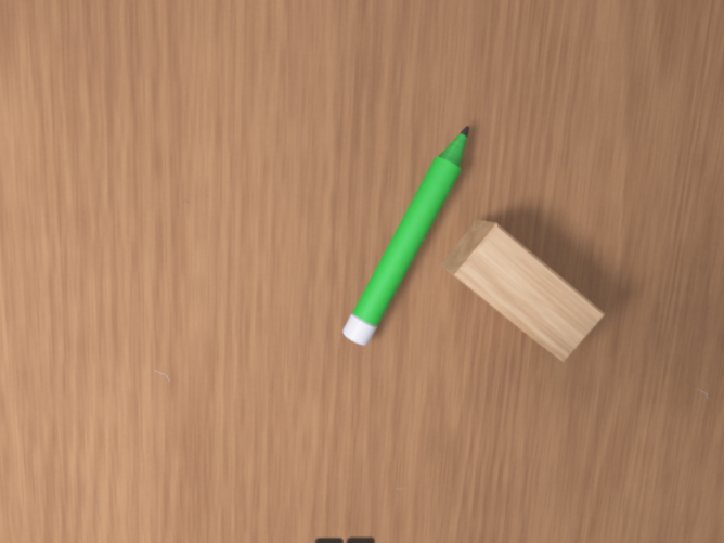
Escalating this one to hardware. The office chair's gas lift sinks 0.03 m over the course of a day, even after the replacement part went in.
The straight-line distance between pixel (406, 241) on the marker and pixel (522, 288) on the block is 0.06 m.
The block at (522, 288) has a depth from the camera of 0.24 m.
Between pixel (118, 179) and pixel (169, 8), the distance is 0.09 m.
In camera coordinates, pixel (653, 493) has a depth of 0.3 m.
